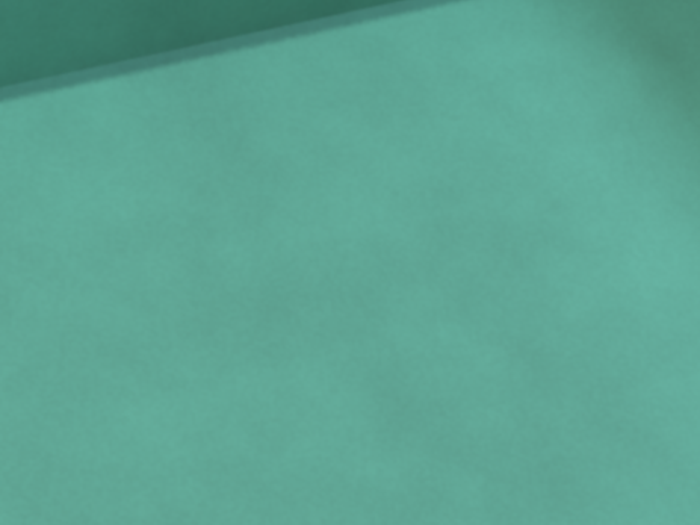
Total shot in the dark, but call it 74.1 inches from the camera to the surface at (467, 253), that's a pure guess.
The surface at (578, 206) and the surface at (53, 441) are 4.3 inches apart.
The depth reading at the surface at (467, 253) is 18.6 inches.
